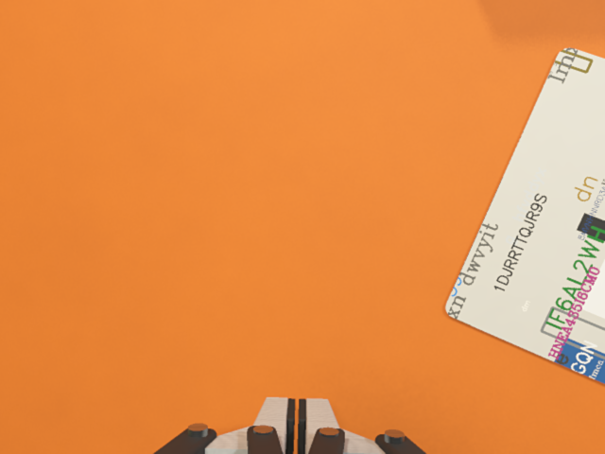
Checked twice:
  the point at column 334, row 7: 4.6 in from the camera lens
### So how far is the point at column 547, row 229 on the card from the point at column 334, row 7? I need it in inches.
2.7

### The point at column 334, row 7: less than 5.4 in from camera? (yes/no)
Yes.

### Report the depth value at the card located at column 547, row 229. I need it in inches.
4.3

